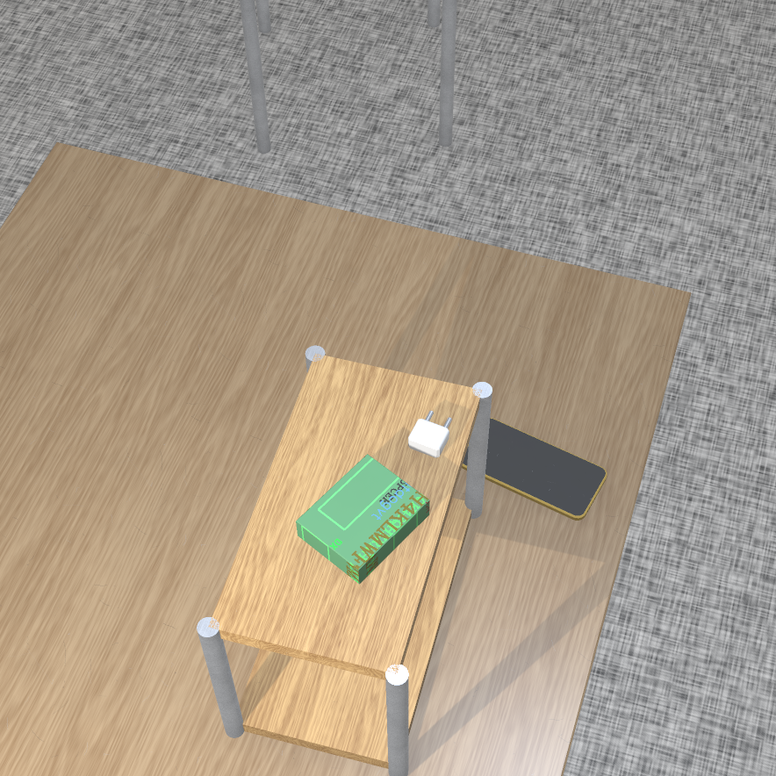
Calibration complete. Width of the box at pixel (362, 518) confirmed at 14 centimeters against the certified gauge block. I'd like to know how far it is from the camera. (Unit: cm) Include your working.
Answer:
True size ~ 14.0 cm (from the question)
Endpoints: (324, 556), (400, 479)
Size in the image = sqrt((400 - 324)**2 + (556 - 479)**2) = 108 px
Focal length ~ 1380 px
Distance from the camera = focal length * true size / size in the image = 1380 * 14.0 / 108 = 178.9 cm
